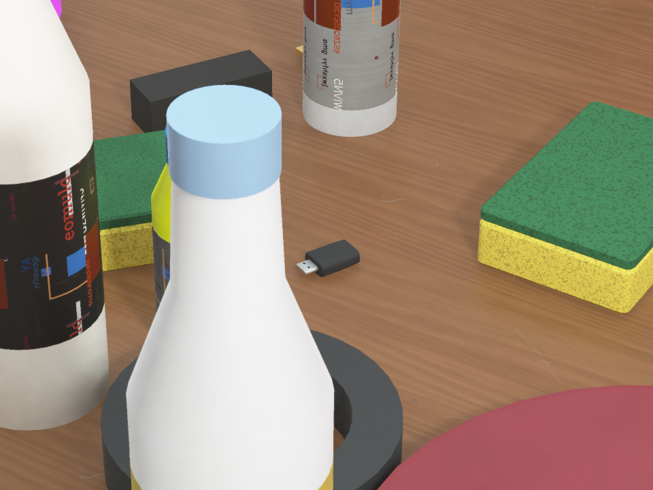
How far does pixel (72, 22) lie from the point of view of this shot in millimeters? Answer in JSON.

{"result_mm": 1023}

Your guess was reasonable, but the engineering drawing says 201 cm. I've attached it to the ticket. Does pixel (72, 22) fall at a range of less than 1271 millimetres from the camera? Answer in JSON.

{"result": false}

